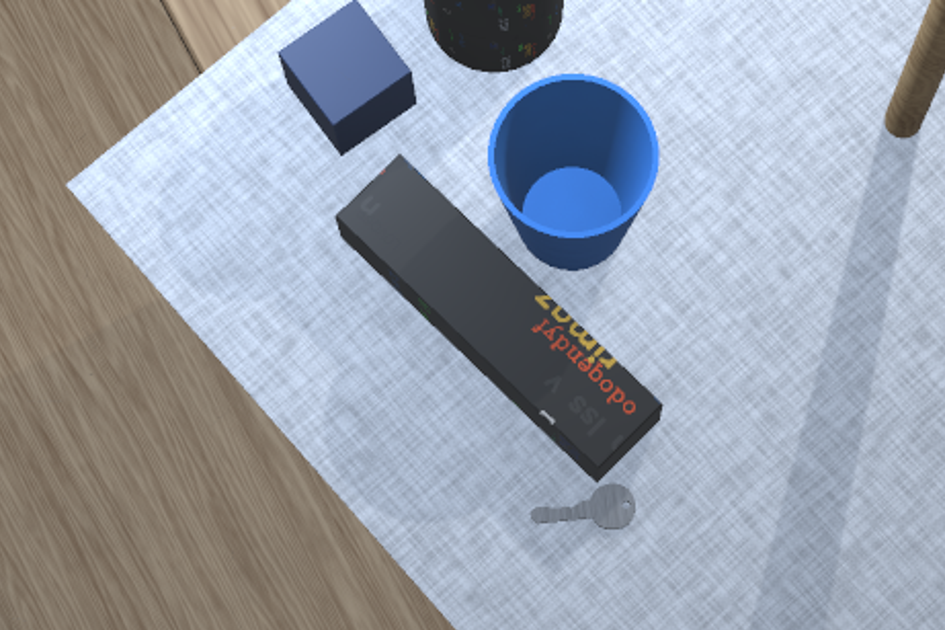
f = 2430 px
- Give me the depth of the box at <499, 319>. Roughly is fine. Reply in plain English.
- Roughly 119 cm from the viewpoint.
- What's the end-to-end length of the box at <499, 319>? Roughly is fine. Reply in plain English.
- 18 cm or so.
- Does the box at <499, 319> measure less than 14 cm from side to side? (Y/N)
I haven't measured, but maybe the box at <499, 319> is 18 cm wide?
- Y
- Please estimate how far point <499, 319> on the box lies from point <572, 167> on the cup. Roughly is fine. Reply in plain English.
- I'd say 10 cm.
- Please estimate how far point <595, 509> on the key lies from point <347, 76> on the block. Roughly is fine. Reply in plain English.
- 25 cm or so.
